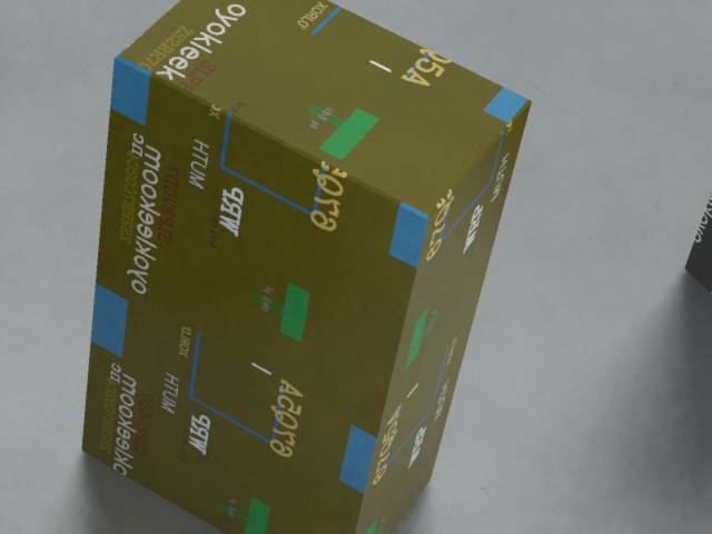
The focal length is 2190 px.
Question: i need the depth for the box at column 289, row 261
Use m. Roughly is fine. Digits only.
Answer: 0.59

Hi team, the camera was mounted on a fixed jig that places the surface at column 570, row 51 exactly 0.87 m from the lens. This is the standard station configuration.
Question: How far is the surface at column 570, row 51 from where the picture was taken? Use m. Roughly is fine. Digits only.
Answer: 0.87

